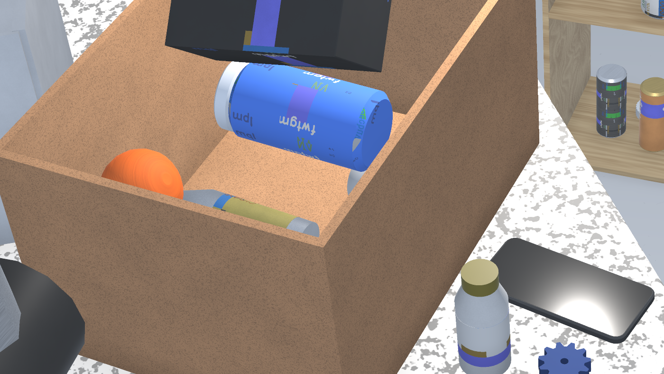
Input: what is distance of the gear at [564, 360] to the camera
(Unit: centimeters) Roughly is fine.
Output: 137 centimeters
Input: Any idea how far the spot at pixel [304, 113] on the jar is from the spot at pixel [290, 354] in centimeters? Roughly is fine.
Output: 24 centimeters
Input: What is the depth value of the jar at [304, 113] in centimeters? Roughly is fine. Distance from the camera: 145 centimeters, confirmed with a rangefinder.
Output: 145 centimeters
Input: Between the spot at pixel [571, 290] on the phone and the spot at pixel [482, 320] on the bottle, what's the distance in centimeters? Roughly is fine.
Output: 13 centimeters
